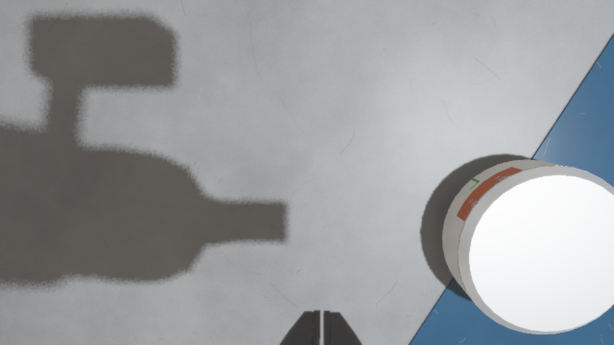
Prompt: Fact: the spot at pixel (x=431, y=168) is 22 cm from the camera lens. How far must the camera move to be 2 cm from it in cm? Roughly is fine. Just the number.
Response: 20

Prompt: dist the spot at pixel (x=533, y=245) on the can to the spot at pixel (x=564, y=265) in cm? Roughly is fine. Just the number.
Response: 2

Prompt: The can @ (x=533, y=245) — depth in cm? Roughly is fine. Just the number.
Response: 19

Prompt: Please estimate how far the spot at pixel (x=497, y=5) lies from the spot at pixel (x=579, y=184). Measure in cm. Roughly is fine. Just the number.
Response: 10

